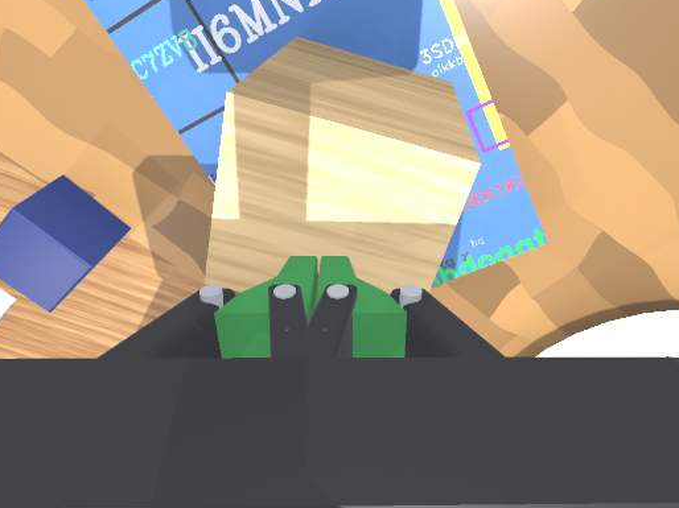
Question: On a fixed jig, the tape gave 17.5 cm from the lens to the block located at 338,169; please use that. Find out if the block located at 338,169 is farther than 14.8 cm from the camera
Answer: Yes

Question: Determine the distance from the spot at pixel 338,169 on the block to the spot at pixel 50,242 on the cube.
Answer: Around 23.5 cm

